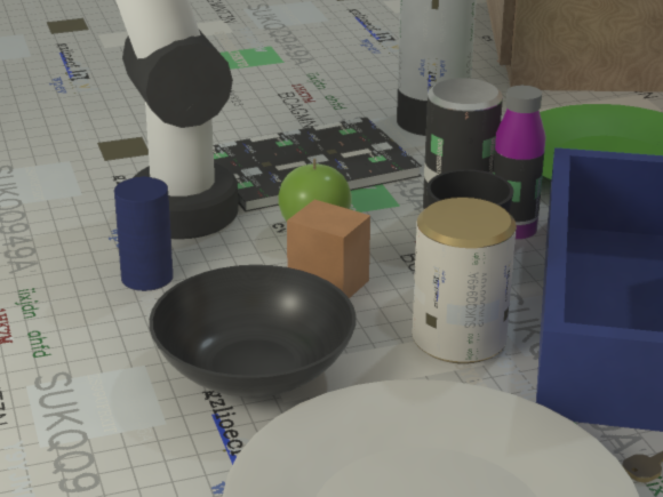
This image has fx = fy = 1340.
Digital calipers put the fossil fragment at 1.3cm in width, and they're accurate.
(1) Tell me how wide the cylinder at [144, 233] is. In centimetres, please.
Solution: 4.3
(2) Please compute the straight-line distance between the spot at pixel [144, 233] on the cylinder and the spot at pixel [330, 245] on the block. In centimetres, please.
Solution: 15.4
